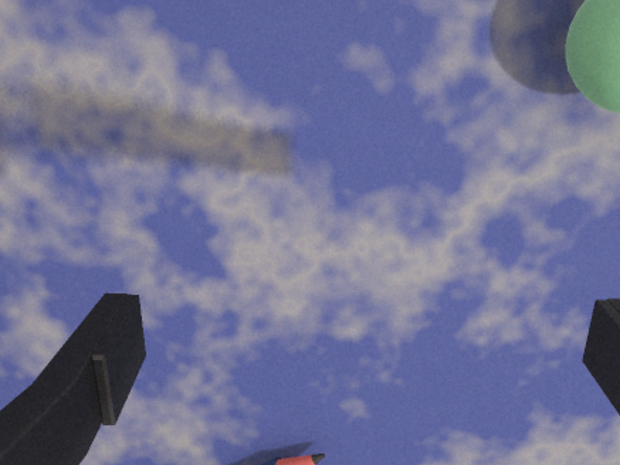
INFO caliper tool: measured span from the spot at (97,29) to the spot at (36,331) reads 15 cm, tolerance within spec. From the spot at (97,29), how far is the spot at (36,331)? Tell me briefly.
From what you told me, 15 cm.
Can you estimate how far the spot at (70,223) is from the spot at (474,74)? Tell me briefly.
19 cm
